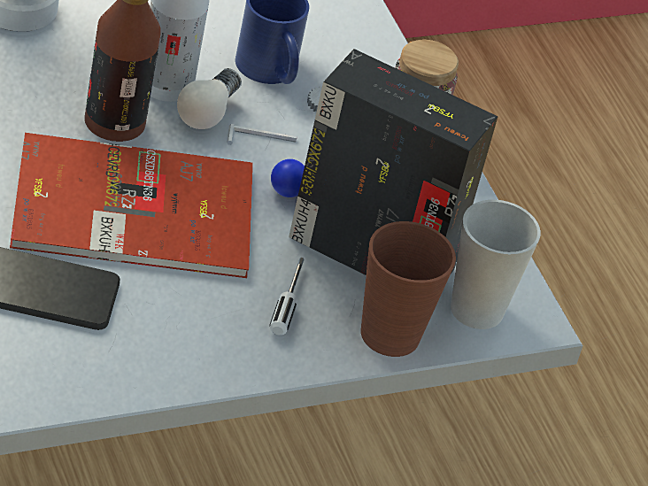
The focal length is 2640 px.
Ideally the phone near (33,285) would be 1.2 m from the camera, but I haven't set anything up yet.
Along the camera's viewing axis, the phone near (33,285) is 2.5 m out.
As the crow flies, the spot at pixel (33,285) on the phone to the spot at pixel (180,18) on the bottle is 0.34 m.
